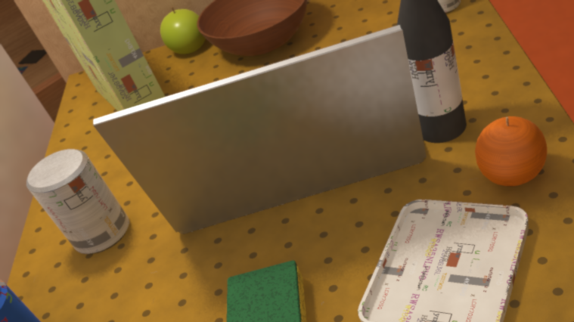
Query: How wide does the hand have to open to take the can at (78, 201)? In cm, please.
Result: 7 cm.
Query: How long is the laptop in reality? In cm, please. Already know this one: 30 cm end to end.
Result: 30 cm.
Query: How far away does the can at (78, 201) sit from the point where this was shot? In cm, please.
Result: 76 cm.
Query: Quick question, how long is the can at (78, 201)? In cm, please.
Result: 12 cm.
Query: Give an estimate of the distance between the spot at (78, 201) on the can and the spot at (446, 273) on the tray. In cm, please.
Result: 41 cm.
